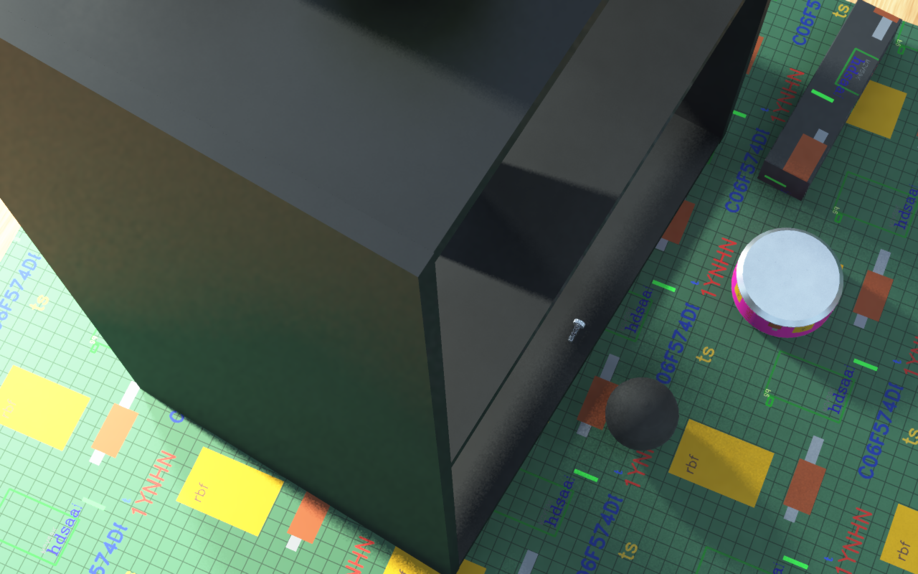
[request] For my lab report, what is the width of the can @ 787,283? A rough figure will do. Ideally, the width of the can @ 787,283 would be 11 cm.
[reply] 8 cm
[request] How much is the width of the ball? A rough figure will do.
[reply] 6 cm
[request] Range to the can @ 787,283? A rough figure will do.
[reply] 119 cm
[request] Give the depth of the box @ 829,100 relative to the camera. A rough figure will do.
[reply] 125 cm
